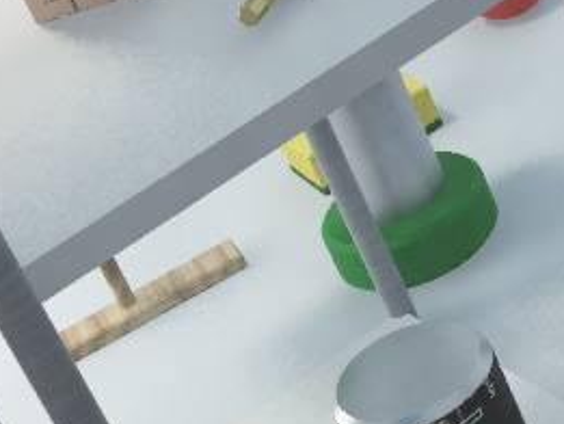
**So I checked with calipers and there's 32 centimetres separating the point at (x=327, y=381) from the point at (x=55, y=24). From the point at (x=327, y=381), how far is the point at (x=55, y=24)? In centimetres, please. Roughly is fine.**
32 centimetres.

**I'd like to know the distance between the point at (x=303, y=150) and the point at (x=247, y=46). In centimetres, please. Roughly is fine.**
Approximately 57 centimetres.

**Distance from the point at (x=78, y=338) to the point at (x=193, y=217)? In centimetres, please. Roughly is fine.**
Approximately 15 centimetres.

